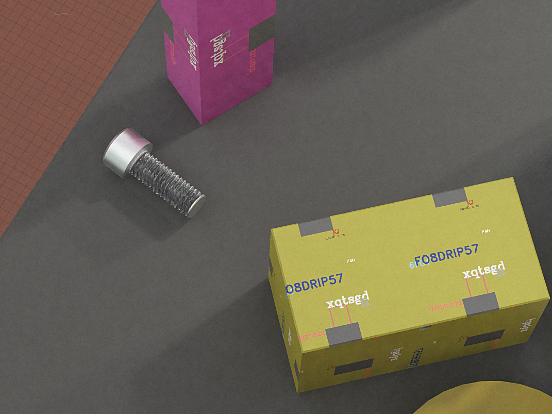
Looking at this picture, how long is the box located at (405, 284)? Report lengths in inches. 5.4 in.
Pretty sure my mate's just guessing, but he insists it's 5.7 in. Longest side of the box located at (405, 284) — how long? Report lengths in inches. 5.4 in.
